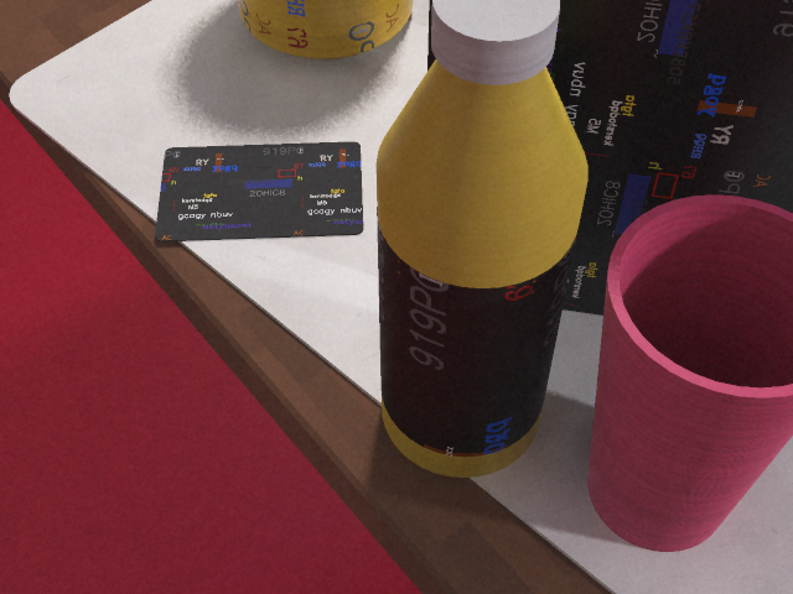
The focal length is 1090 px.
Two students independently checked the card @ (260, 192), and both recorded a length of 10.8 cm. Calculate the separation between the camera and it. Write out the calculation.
Actual span = 10.8 cm (from the question)
Edges: (160, 194), (360, 188)
Span in pixels = sqrt((360 - 160)^2 + (194 - 188)^2) = 200 px
Distance = focal length * actual span / span in pixels = 1090 * 10.8 / 200 = 58.9 cm
